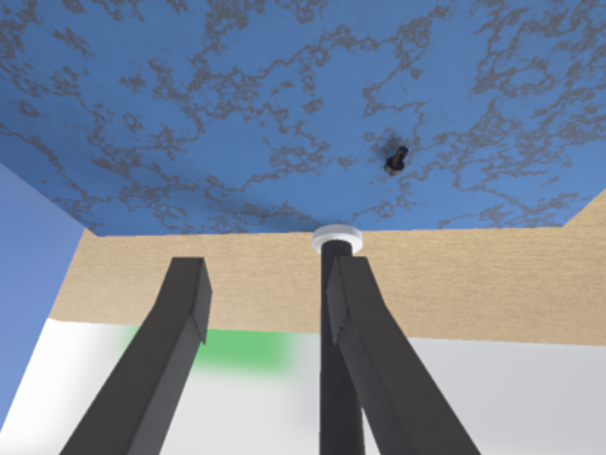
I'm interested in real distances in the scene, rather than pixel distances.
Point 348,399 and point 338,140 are 32.6 cm apart.
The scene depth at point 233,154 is 42.7 cm.
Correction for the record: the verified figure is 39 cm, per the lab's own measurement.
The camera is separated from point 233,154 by 39 cm.
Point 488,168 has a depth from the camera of 40.7 cm.
